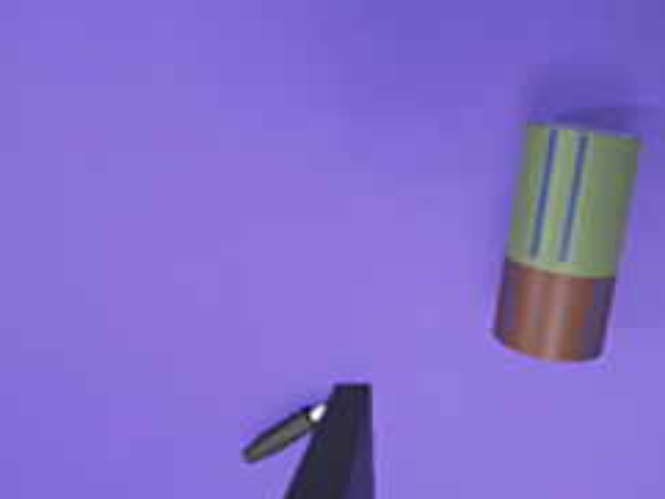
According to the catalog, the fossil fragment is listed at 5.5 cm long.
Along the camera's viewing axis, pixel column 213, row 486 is 21.8 cm out.
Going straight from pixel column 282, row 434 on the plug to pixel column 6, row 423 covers 8 cm.
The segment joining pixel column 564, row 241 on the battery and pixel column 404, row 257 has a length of 4.7 cm.
